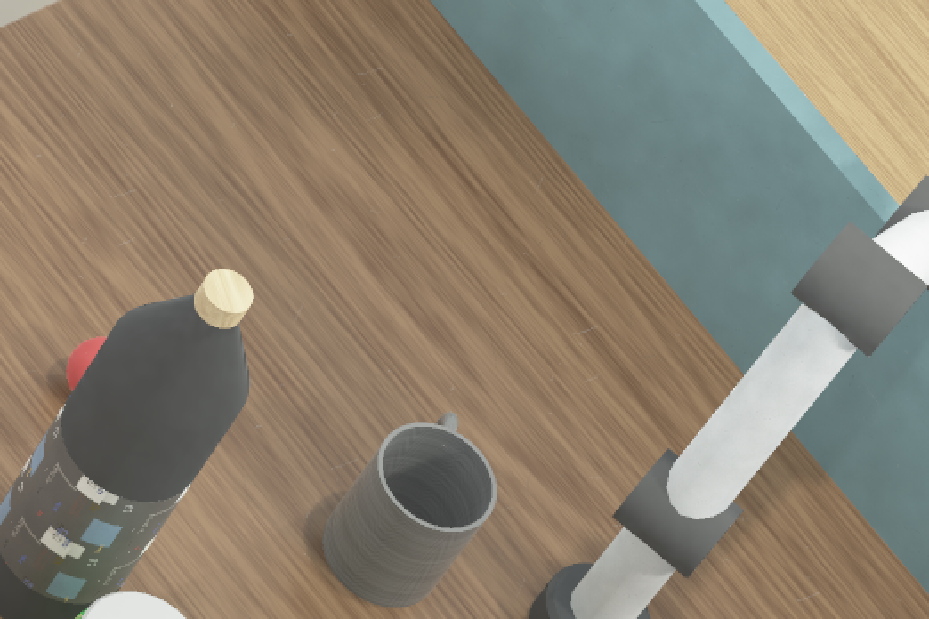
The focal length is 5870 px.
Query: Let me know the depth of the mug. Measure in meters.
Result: Approx. 3.57 metres
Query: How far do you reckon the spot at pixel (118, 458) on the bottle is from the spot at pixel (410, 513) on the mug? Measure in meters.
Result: Approx. 0.26 metres
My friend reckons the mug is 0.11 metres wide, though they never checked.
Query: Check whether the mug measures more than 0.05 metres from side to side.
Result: Yes
